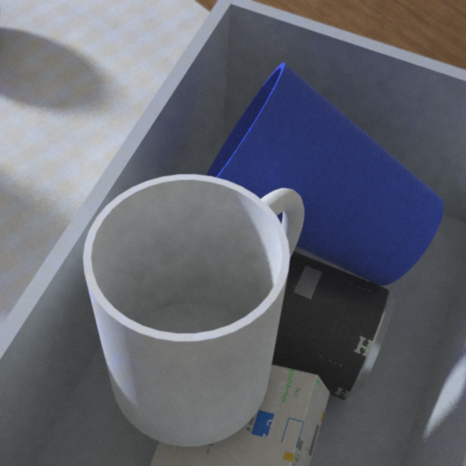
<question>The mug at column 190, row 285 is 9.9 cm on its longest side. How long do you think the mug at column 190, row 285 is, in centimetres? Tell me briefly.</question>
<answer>The answer is 9.9 cm.</answer>
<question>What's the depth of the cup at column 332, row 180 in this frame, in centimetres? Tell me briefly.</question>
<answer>26.2 cm from the camera.</answer>
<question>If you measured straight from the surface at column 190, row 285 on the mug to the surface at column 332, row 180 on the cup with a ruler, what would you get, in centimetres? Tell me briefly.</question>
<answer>7.1 cm</answer>
